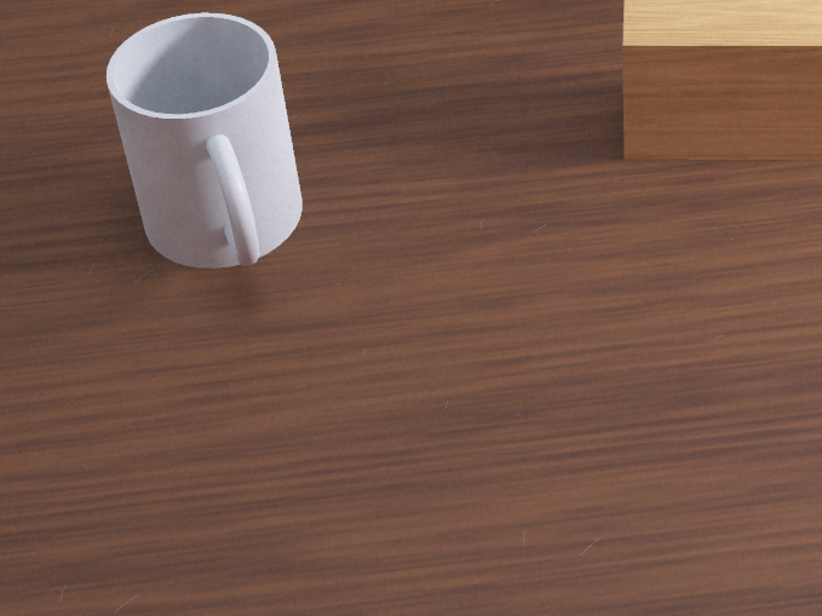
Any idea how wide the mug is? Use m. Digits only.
0.07
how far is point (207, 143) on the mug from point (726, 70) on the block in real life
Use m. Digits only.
0.231
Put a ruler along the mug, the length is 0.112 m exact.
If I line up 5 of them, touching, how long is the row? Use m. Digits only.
0.56
